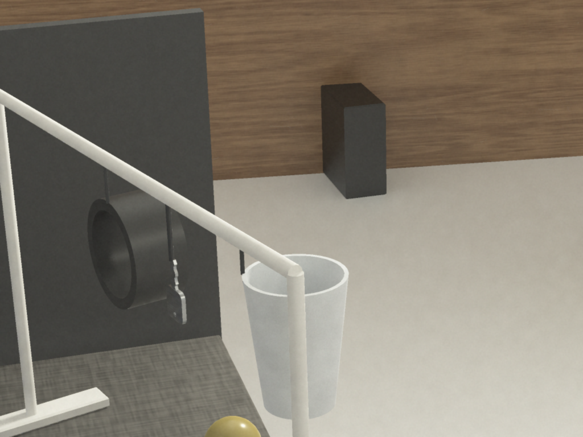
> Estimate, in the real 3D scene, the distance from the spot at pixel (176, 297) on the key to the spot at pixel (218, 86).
About 116.9 in.
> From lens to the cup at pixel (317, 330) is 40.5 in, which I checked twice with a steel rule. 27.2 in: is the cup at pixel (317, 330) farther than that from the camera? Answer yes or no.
Yes.
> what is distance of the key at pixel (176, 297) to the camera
About 45.7 in.
